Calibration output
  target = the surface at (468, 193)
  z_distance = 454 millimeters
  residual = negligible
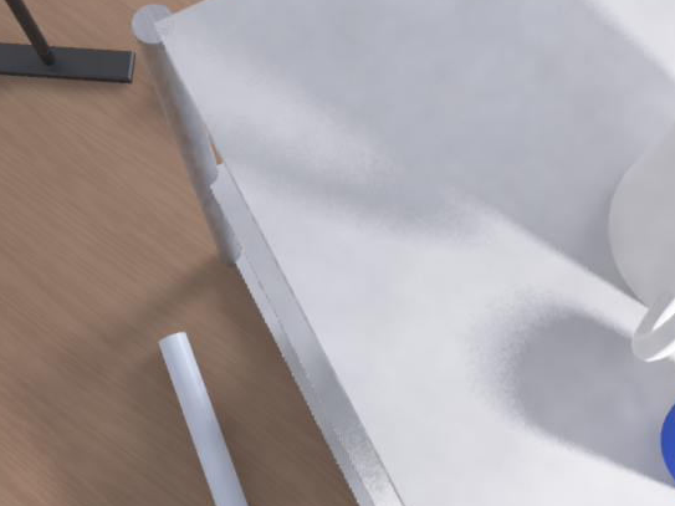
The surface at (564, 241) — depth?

449 millimeters.

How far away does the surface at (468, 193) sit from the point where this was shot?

454 millimeters.

